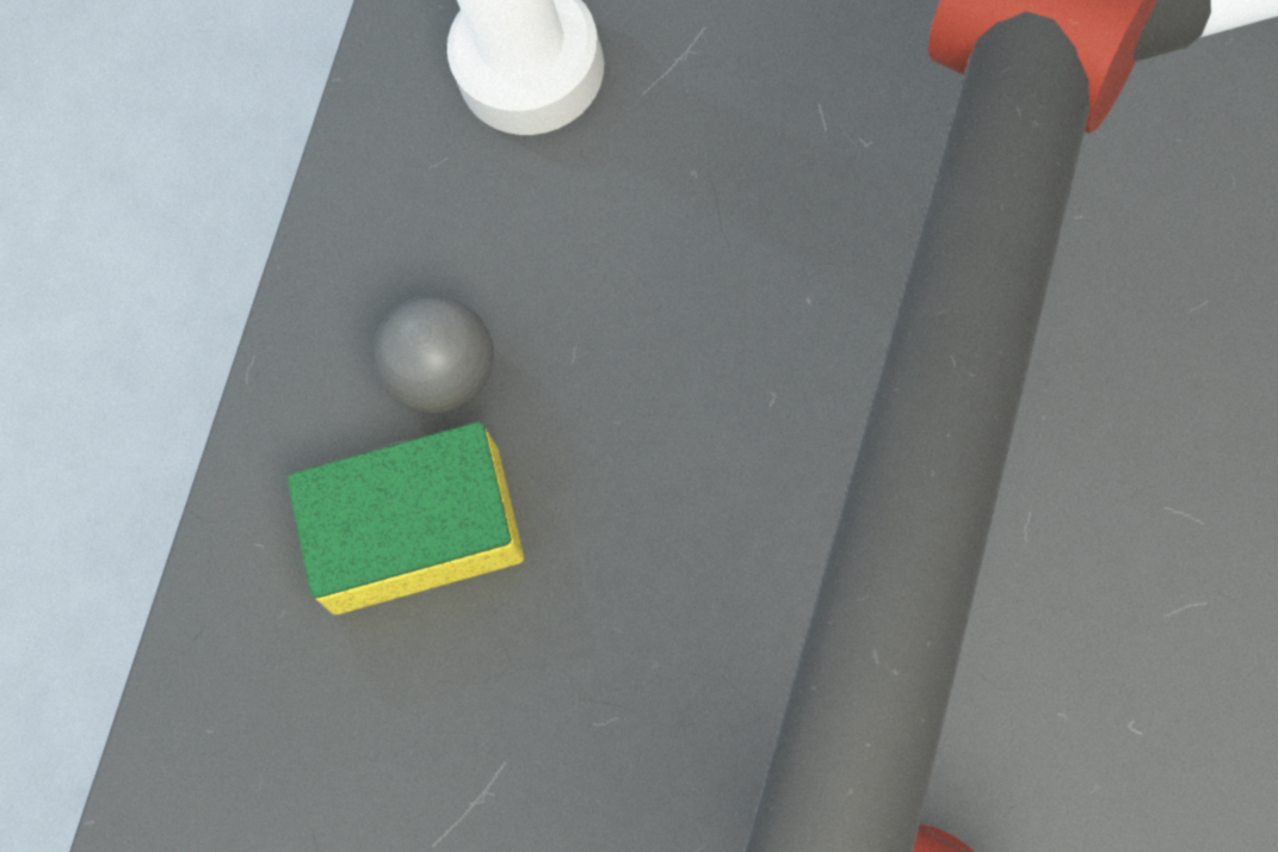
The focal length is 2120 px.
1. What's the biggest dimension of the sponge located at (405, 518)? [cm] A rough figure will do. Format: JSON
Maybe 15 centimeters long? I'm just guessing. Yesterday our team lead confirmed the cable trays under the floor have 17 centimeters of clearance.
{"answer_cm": 10}
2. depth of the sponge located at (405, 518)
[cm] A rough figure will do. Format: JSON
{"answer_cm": 97}
